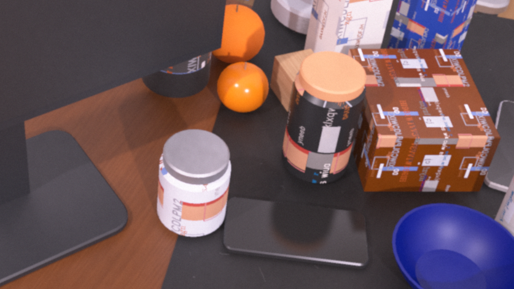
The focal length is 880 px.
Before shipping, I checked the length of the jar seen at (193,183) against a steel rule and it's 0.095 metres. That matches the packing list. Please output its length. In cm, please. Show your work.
True size = 9.5 cm (from the question)
There's nothing to calculate: the length is 9.5 cm.
